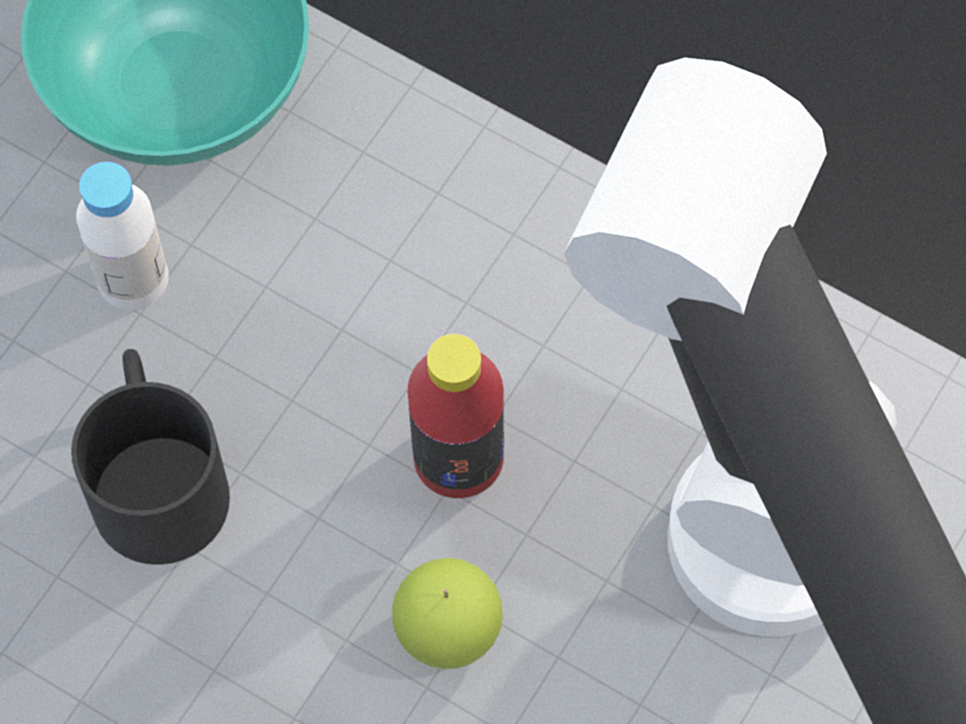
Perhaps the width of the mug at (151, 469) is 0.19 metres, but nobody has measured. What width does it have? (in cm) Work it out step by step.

Depth: about 159.9 cm
Edges: (79, 484), (213, 431)
Size in pixels = sqrt((213 - 79)^2 + (484 - 431)^2) = 144 px
Focal length: about 2700 px
Physical size = depth * size in pixels / focal length = 159.9 * 144 / 2700 = 8.5 cm
